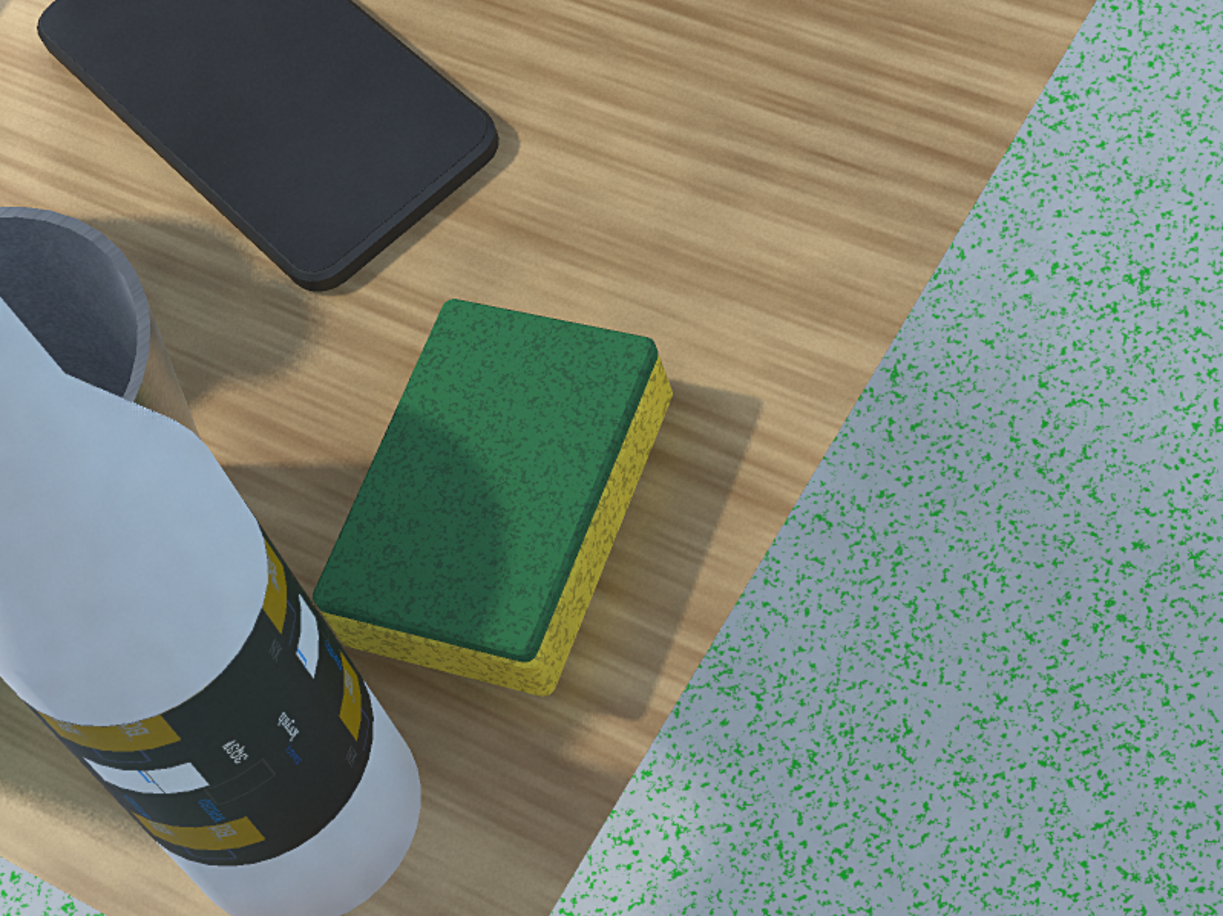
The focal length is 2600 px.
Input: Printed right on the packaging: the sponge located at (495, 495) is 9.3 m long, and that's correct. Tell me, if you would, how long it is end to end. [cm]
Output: It looks closer to 9.3 centimetres, so I'd double-check that 9.3 m.
